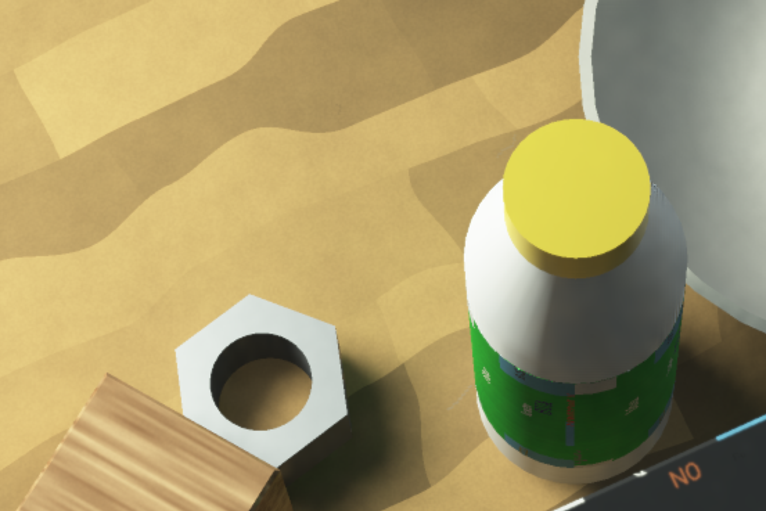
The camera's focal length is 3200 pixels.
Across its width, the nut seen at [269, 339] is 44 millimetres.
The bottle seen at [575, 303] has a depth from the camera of 793 millimetres.
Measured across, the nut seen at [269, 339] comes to 44 millimetres.
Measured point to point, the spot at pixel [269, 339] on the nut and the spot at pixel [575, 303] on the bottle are 153 millimetres apart.
